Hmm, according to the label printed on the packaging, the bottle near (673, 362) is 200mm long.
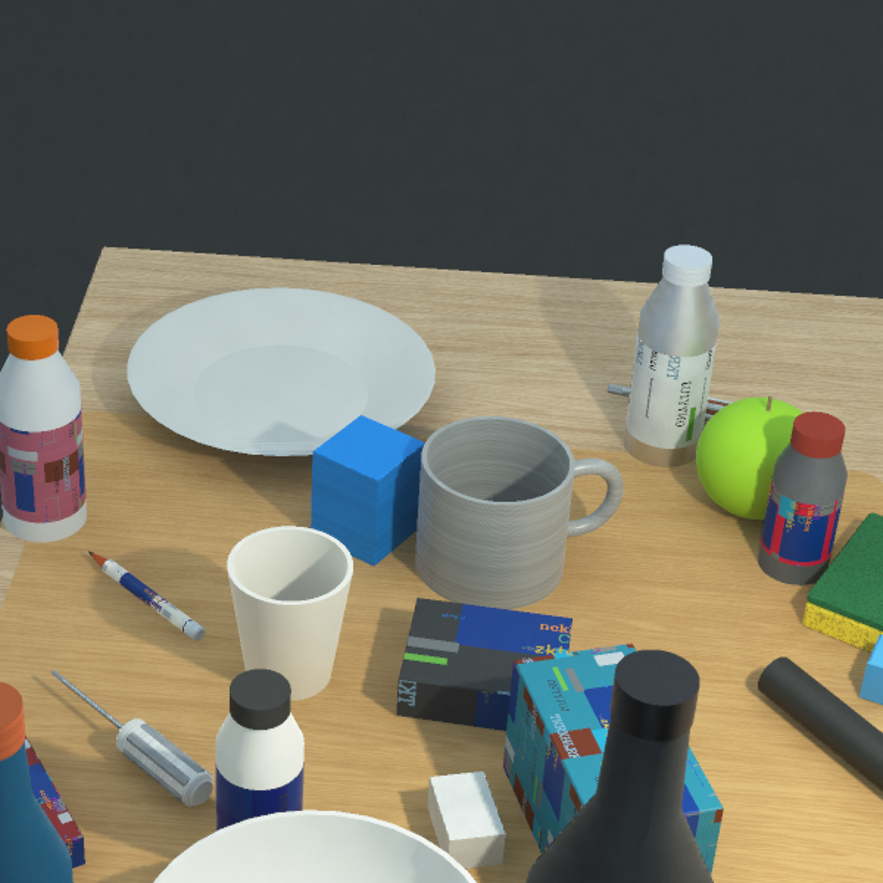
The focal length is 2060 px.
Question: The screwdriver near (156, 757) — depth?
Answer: 1456mm

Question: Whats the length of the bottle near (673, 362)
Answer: 200mm

